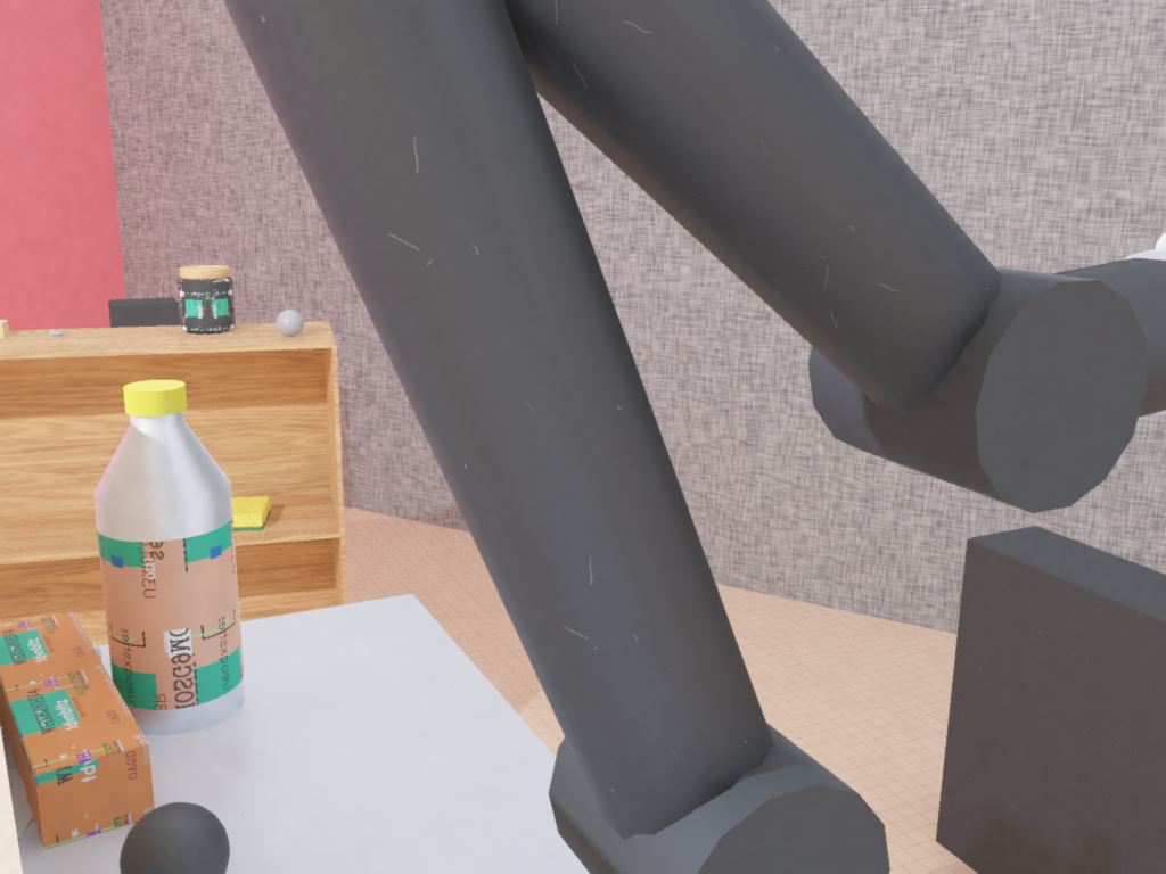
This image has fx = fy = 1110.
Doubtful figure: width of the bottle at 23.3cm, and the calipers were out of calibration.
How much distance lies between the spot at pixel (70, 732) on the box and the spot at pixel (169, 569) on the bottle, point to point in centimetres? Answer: 9.1
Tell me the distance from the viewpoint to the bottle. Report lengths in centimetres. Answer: 57.3
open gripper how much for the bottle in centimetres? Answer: 6.6
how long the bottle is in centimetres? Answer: 18.9
